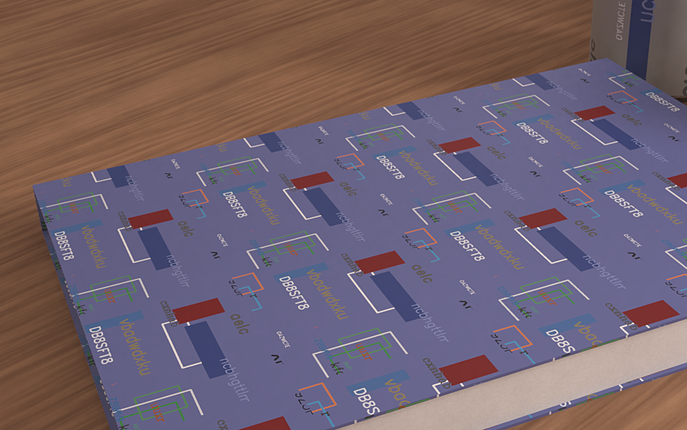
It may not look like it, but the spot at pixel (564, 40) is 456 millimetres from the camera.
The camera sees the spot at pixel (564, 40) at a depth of 456 millimetres.
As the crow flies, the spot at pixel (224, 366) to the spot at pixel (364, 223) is 69 millimetres.
